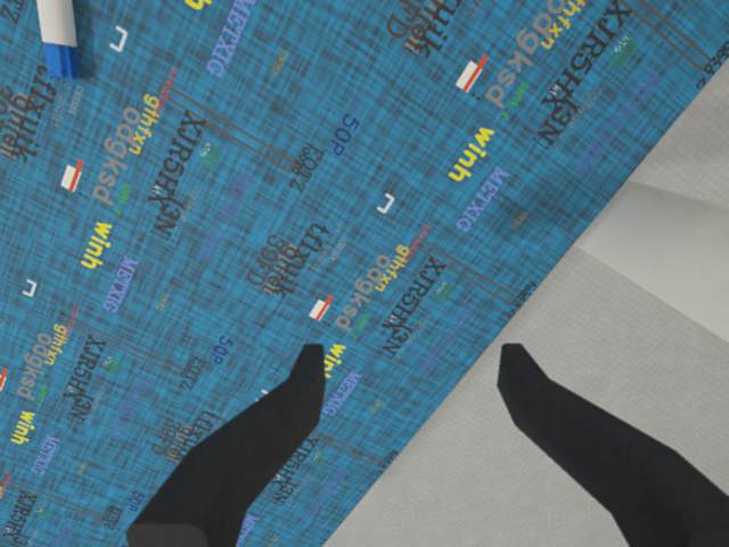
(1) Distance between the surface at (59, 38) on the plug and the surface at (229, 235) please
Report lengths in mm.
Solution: 121
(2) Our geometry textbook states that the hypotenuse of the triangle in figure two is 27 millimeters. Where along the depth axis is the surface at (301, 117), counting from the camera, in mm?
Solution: 226
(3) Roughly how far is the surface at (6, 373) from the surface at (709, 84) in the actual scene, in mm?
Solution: 1229
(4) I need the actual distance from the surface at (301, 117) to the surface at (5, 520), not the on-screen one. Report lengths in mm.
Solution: 390
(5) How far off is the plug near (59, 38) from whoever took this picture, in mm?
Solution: 199
